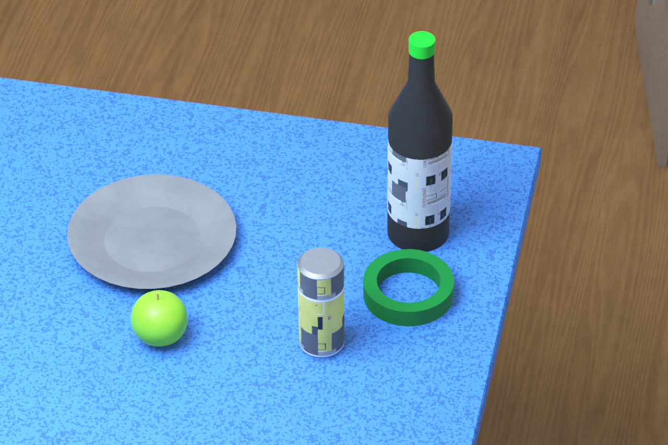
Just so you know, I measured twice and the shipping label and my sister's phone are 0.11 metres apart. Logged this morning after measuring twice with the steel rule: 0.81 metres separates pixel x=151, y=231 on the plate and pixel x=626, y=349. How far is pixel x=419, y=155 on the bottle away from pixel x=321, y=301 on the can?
0.18 metres

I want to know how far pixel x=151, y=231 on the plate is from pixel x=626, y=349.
0.81 metres

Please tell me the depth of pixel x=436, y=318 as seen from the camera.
2.57 metres

